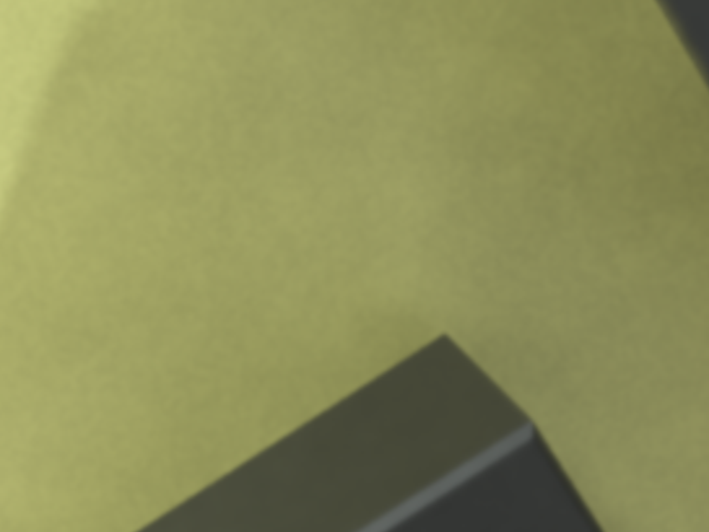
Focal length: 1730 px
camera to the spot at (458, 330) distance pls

6.5 in from the camera.

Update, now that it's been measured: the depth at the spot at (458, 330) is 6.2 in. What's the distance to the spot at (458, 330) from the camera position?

I'll go with the given 6.2 in.

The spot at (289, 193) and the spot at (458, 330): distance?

Straight line: 0.8 in.

